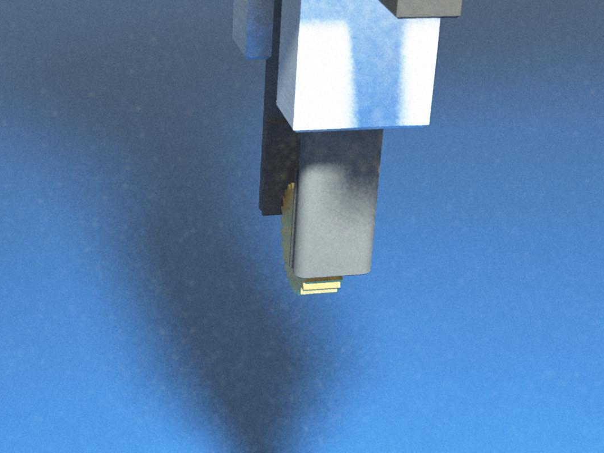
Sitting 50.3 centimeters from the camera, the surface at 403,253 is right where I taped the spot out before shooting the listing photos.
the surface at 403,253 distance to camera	50.3 centimeters
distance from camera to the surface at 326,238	23.8 centimeters
